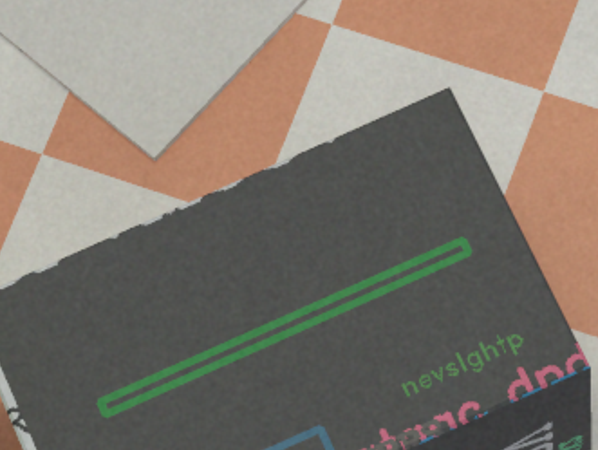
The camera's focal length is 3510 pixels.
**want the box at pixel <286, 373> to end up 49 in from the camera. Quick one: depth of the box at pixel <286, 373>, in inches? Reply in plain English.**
The camera sees the box at pixel <286, 373> at a depth of 29.9 in.

